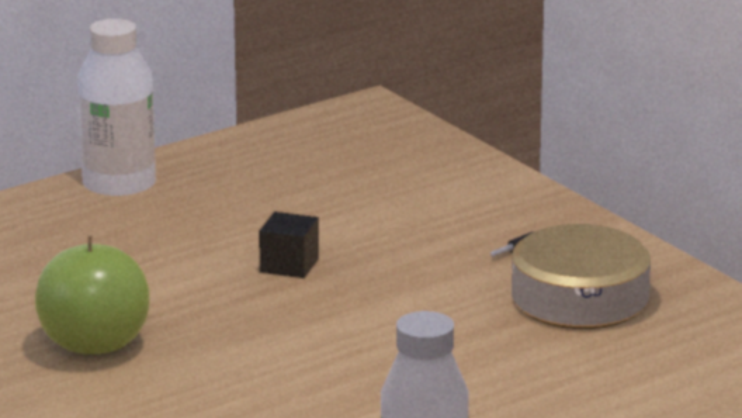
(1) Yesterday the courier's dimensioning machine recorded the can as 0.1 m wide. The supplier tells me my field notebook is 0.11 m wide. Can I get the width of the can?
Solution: 0.1 m
